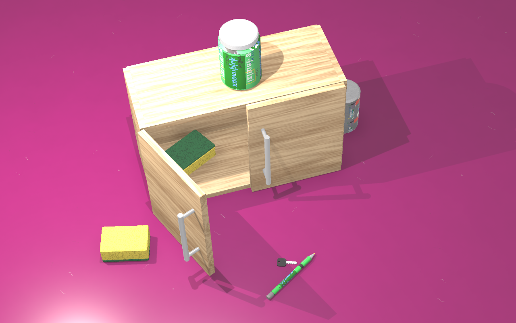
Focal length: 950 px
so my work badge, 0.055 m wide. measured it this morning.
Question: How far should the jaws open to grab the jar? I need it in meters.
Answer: 0.08 m

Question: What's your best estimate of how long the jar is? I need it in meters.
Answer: 0.14 m

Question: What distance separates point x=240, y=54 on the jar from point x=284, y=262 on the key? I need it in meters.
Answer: 0.44 m

